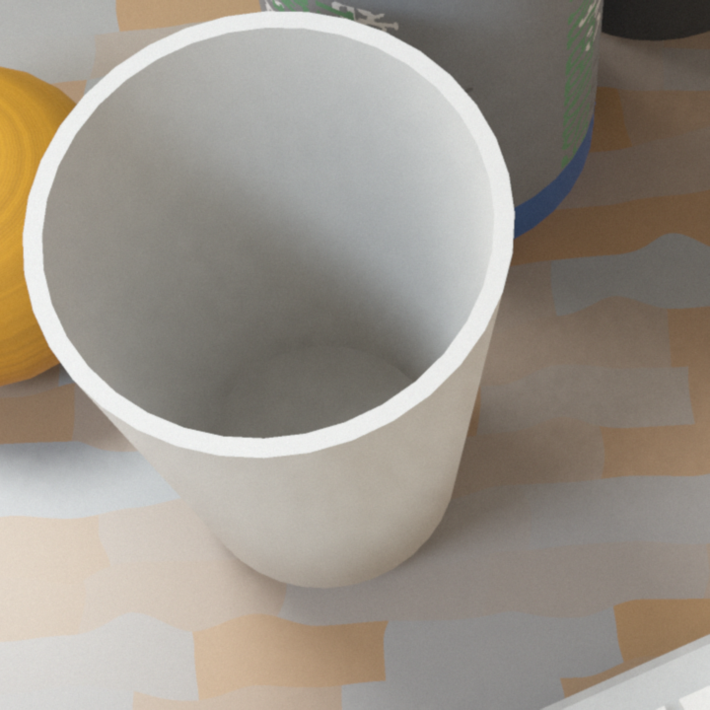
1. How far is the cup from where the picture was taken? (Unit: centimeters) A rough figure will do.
40 centimeters
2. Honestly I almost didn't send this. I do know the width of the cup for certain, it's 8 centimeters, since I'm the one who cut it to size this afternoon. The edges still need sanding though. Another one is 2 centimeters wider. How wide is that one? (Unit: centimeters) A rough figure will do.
10 centimeters
